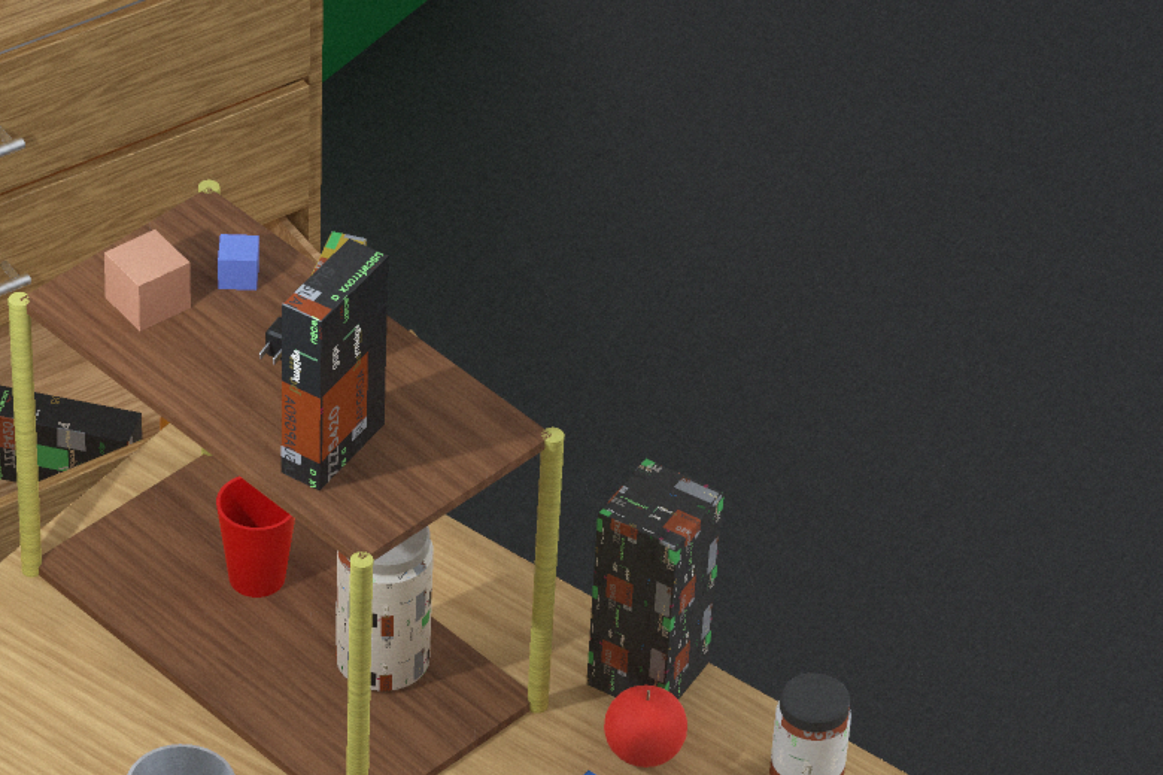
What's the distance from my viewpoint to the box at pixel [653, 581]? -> 4.05 meters
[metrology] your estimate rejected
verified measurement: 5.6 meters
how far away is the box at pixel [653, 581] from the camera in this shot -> 5.6 meters
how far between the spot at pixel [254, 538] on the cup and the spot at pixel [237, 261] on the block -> 0.36 meters
